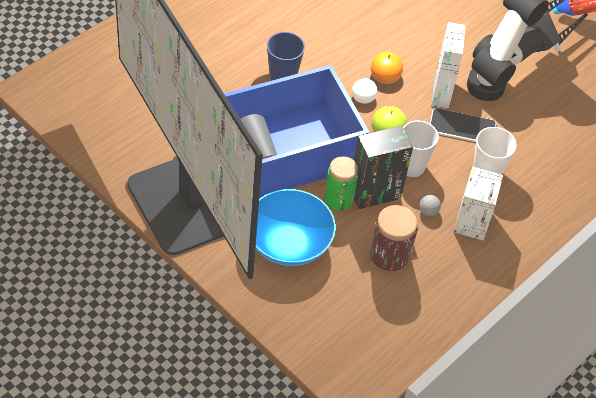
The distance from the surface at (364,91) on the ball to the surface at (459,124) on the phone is 22 centimetres.
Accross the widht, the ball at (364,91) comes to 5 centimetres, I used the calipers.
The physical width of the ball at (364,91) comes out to 5 centimetres.
